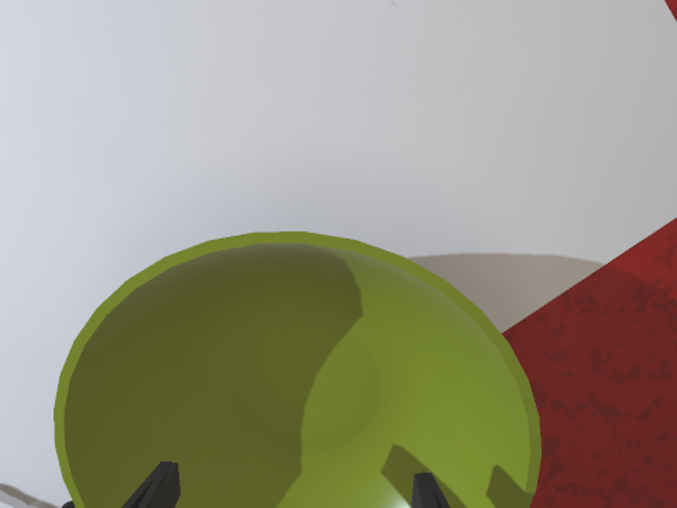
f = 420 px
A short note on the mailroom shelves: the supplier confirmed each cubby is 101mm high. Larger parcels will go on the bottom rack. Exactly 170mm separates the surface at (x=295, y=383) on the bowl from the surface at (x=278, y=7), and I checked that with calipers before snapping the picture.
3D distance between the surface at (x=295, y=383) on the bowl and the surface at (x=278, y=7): 170mm
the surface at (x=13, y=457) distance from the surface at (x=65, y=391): 132mm
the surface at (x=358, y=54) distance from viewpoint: 173mm
